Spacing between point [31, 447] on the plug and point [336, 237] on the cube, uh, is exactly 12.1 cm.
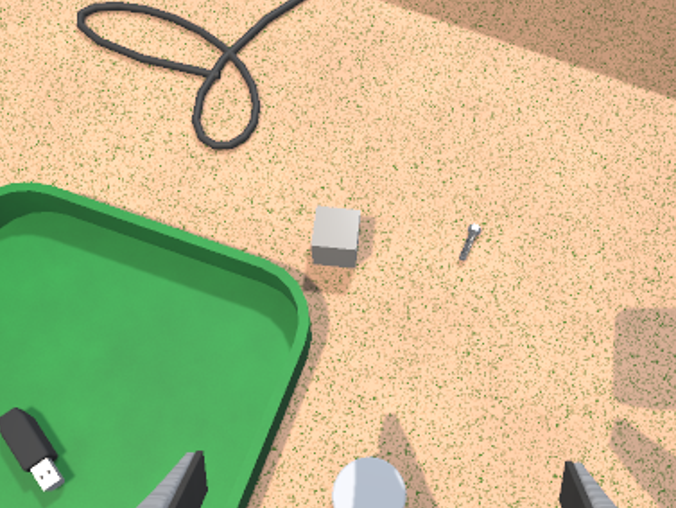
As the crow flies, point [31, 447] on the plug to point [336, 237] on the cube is 12.1 cm.
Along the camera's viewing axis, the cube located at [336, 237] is 22.3 cm out.
